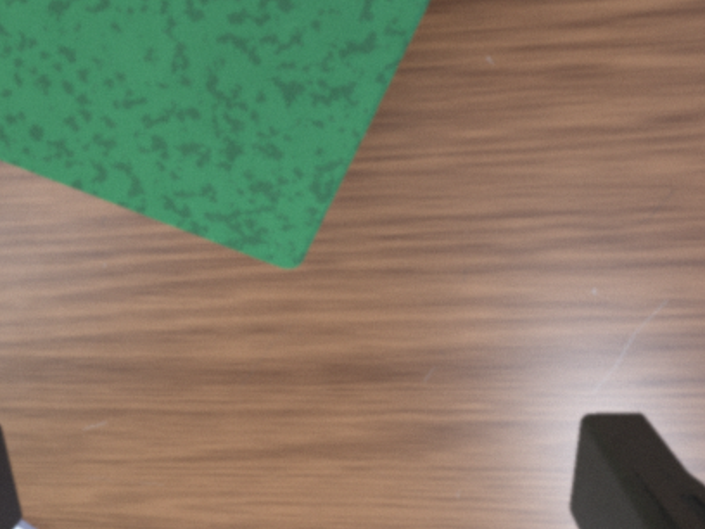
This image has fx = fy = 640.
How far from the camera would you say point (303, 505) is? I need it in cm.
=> 23.9 cm
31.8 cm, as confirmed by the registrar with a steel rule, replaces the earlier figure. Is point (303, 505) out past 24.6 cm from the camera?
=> Yes
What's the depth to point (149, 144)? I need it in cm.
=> 15.6 cm
